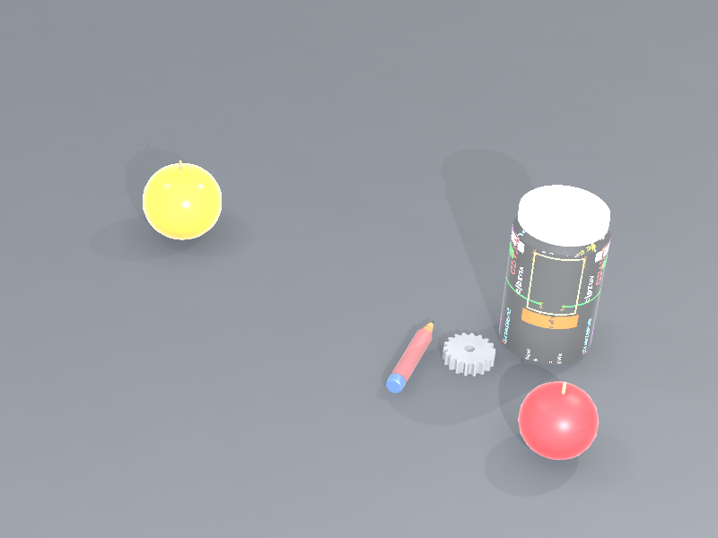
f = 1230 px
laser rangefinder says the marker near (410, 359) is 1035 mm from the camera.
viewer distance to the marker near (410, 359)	1035 mm
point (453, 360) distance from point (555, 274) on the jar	117 mm
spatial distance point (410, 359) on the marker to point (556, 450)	160 mm
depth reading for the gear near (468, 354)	1046 mm
